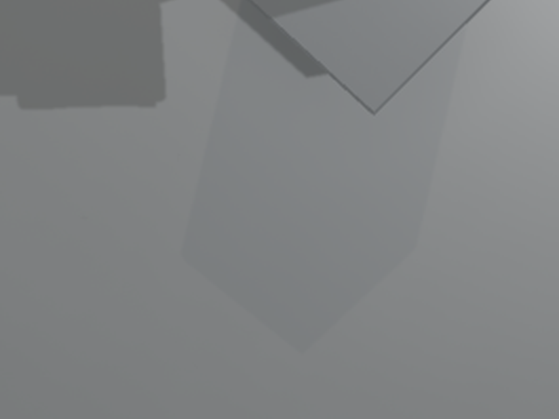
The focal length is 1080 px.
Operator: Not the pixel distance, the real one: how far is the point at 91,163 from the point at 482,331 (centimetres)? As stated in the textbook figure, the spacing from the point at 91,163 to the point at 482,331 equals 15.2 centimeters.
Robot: 15.2
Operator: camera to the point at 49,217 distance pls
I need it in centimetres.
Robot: 38.6
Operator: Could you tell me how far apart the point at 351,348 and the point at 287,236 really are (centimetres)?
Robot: 5.1
